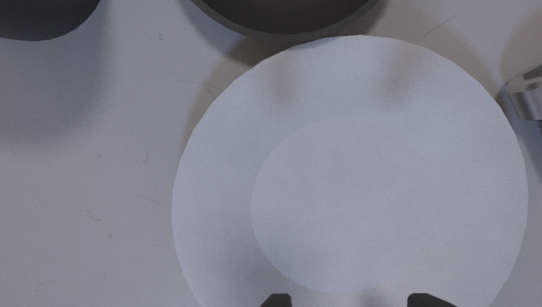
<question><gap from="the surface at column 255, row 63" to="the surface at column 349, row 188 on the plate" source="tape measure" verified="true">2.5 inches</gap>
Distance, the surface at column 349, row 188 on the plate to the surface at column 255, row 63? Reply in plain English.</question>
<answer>Going straight from the surface at column 349, row 188 on the plate to the surface at column 255, row 63 covers 2.5 inches.</answer>
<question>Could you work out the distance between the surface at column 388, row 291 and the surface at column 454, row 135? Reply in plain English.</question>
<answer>The surface at column 388, row 291 and the surface at column 454, row 135 are 2.8 inches apart.</answer>
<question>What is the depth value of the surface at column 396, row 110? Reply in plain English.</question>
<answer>The surface at column 396, row 110 is at a depth of 6.3 inches.</answer>
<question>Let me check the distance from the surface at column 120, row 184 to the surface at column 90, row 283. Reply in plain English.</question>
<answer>Straight-line distance, the surface at column 120, row 184 to the surface at column 90, row 283: 1.9 inches.</answer>
